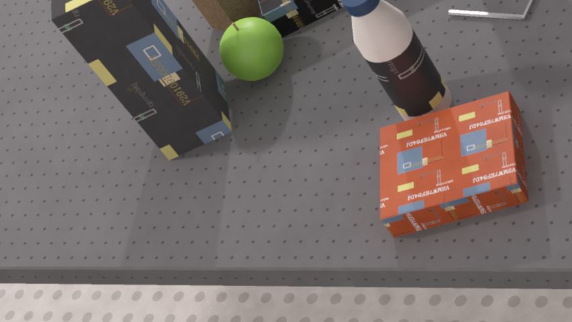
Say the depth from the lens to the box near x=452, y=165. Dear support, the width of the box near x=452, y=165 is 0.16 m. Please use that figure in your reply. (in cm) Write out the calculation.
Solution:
True size = 16.0 cm, as given
Opposite edges: (380, 183), (523, 145)
Apparent size = sqrt((523 - 380)^2 + (183 - 145)^2) = 148 px
Focal length: about 1480 px
Distance from the camera = focal length * true size / apparent size = 1480 * 16.0 / 148 = 160.0 cm
